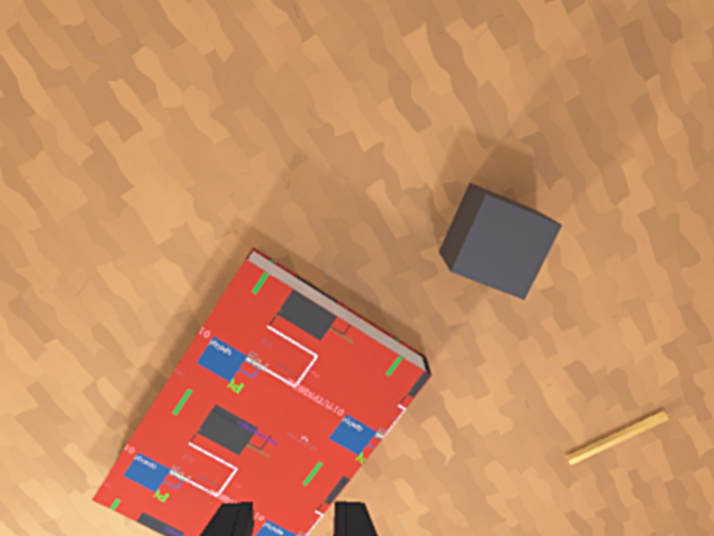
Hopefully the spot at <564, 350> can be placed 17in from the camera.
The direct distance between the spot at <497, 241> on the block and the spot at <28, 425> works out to 13.9in.
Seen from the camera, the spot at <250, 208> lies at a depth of 15.5in.
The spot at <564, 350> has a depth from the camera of 16.7in.
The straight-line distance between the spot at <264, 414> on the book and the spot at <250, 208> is 5.4in.
